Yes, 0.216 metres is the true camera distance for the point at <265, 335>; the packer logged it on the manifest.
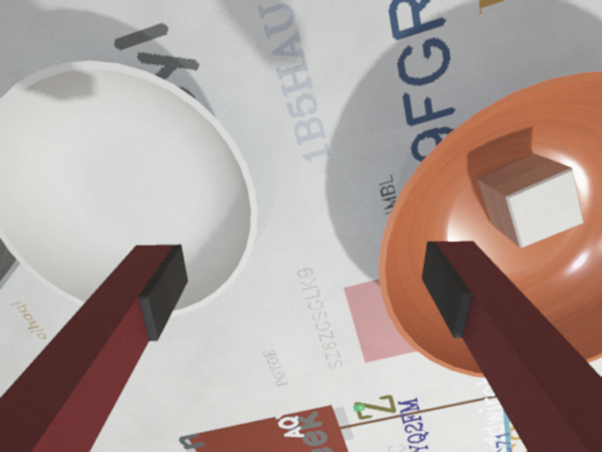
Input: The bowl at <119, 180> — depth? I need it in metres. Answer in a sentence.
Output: The depth is 0.172 metres.
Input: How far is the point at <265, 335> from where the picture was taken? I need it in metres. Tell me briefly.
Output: 0.216 metres from the camera.
